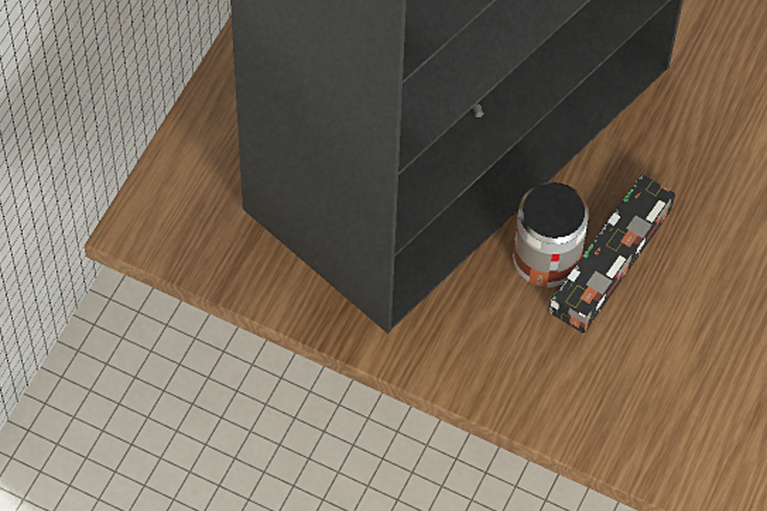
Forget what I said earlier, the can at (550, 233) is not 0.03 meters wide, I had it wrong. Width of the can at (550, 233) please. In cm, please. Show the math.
Distance: about 280.4 cm
Endpoints: (516, 229), (583, 240)
Apparent size = sqrt((583 - 516)^2 + (240 - 229)^2) = 68 px
Focal length: about 2660 px
Actual size = distance * apparent size / focal length = 280.4 * 68 / 2660 = 7.2 cm
